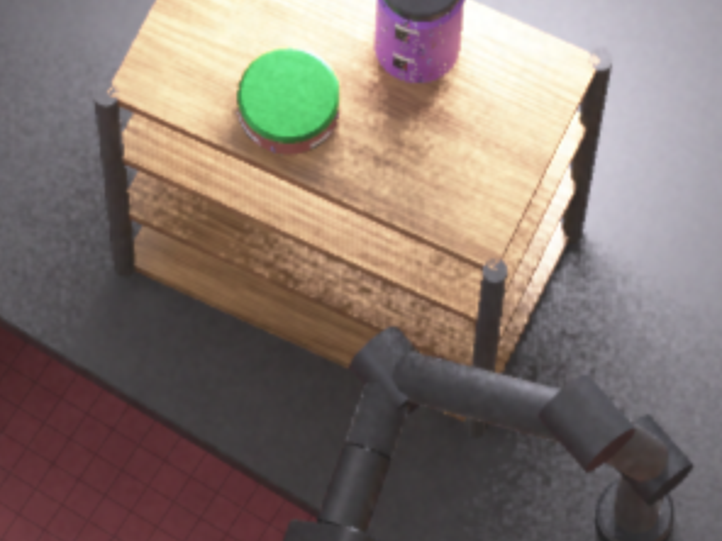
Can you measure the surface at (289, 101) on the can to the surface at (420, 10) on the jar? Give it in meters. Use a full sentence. The segment joining the surface at (289, 101) on the can and the surface at (420, 10) on the jar has a length of 0.15 m.
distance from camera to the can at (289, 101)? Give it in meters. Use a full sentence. The z-distance from the camera to the can at (289, 101) is 3.68 m.
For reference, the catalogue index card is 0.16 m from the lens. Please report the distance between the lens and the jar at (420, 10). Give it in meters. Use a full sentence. The distance between the lens and the jar at (420, 10) is 3.59 m.
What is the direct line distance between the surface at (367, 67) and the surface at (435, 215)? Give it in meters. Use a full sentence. The surface at (367, 67) and the surface at (435, 215) are 0.14 m apart.
